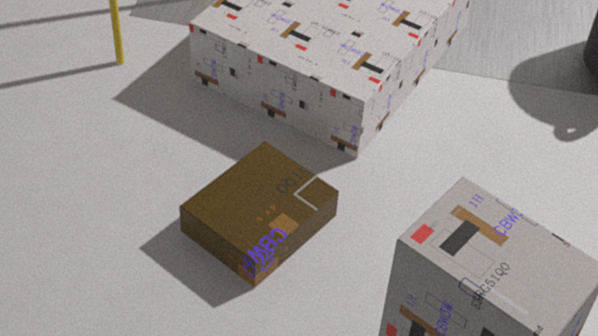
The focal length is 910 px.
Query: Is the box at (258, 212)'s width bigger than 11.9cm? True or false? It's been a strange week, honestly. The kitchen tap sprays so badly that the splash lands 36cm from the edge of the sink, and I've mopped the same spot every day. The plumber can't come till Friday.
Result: False.
